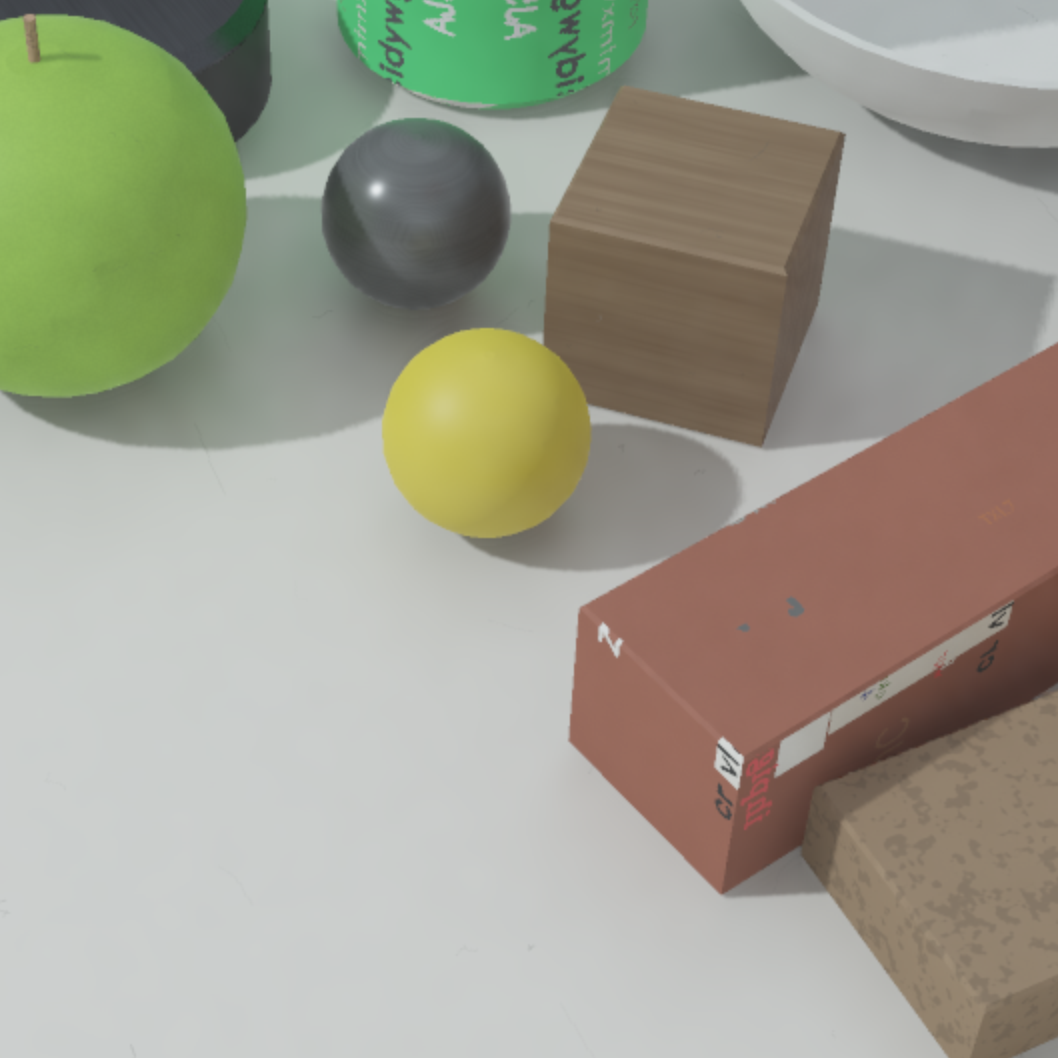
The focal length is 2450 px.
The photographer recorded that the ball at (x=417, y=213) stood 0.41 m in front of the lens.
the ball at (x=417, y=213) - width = 0.03 m
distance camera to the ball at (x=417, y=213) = 0.41 m
